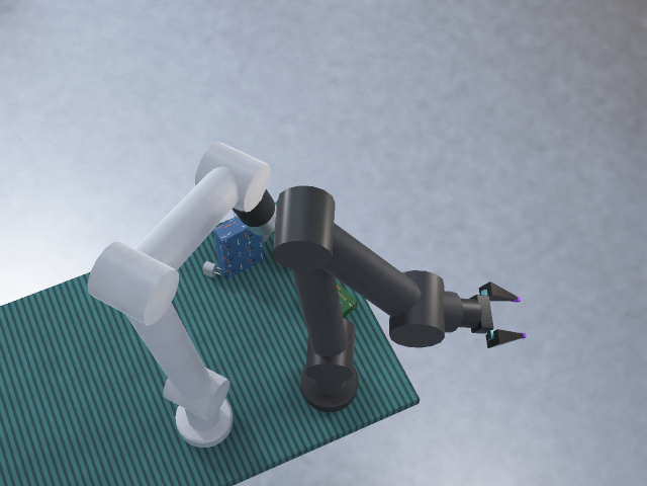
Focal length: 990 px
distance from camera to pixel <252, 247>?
The distance from the camera to pixel <252, 247> is 219 centimetres.
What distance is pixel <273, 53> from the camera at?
In camera coordinates, pixel <273, 53> has a depth of 365 centimetres.
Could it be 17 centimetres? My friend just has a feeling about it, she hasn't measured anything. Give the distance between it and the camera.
Seen from the camera, pixel <273, 53> lies at a depth of 365 centimetres.
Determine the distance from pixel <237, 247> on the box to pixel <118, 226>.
The 3D distance between pixel <237, 247> on the box and pixel <118, 226> comes to 121 centimetres.
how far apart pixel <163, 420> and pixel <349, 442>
Going straight from pixel <163, 420> to pixel <349, 442> covers 94 centimetres.
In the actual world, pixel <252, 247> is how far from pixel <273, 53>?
Pixel <252, 247> and pixel <273, 53> are 162 centimetres apart.
